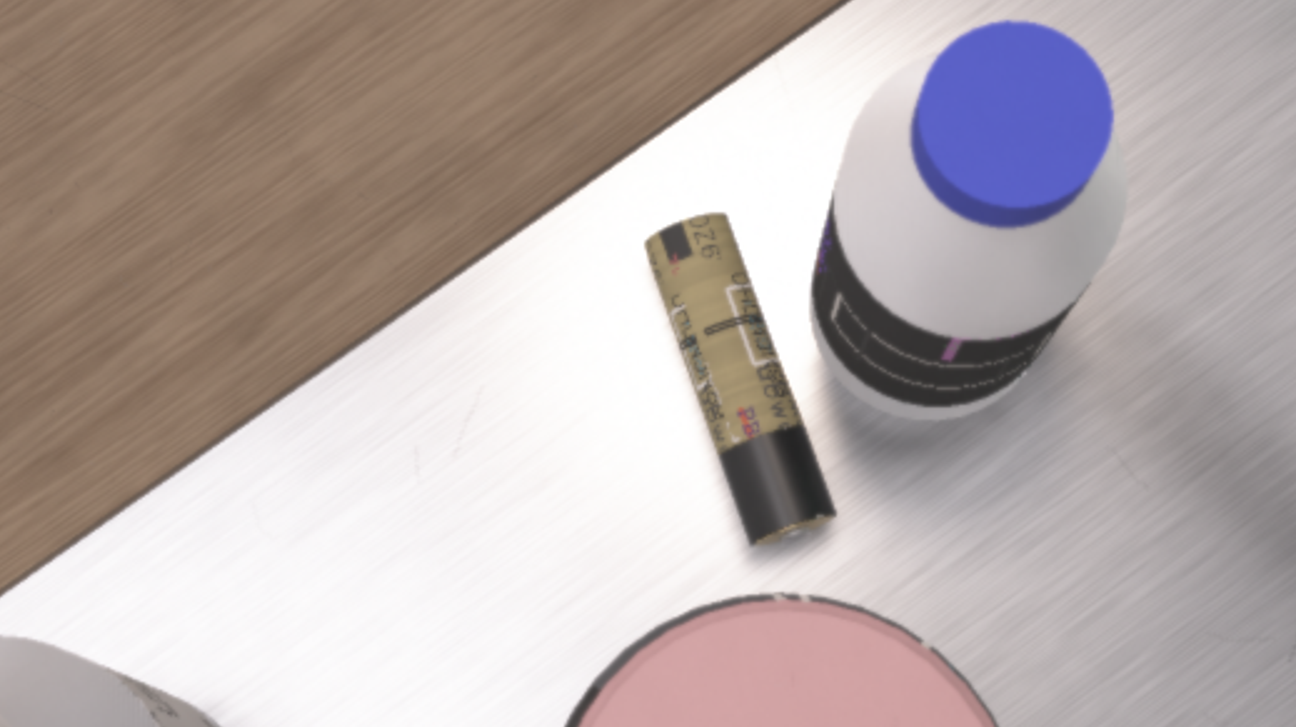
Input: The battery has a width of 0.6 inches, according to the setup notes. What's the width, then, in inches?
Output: 0.6 inches
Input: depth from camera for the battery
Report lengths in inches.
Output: 18 inches
